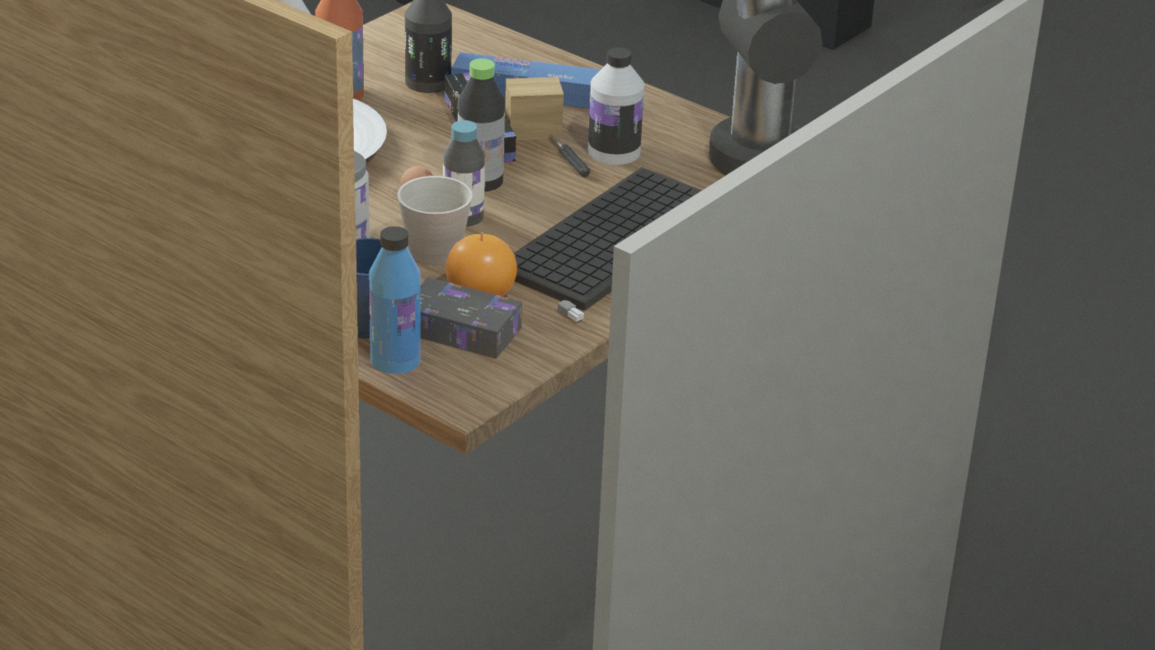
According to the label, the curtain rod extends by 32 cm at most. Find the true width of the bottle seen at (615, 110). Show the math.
Depth: about 294.2 cm
Endpoints: (590, 104), (643, 107)
Span in the image = sqrt((643 - 590)^2 + (107 - 104)^2) = 53 px
Focal length: about 2340 px
True span = depth * span in the image / focal length = 294.2 * 53 / 2340 = 6.7 cm
